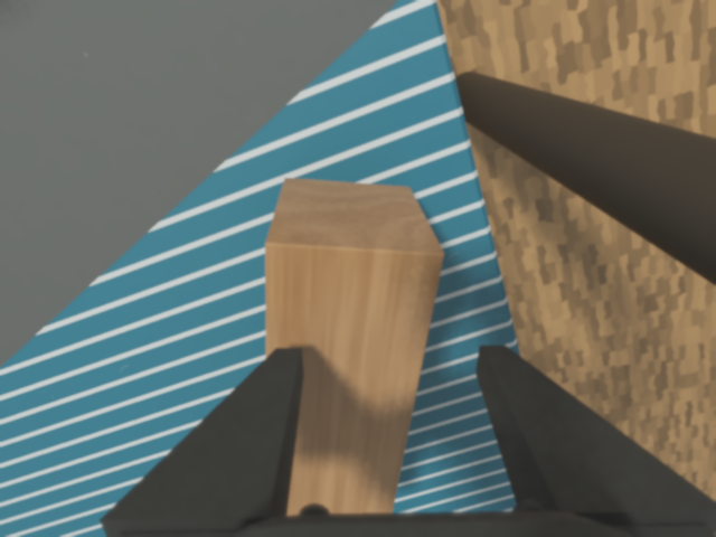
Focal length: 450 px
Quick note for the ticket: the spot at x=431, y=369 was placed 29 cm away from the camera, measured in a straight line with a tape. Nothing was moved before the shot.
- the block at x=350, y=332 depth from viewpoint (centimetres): 17.5
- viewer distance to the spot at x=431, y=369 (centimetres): 29
